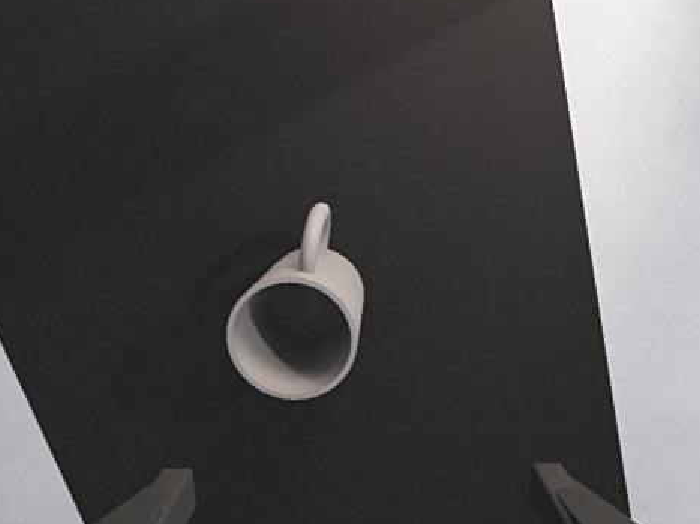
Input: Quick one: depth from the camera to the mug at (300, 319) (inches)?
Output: The camera sees the mug at (300, 319) at a depth of 13.4 inches.
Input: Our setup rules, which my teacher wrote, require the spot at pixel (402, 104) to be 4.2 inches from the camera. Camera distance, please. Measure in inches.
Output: The spot at pixel (402, 104) sits 12.1 inches from the camera.
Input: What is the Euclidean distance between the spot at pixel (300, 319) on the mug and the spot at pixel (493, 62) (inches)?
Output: A straight line from the spot at pixel (300, 319) on the mug to the spot at pixel (493, 62) would be 8.7 inches long.
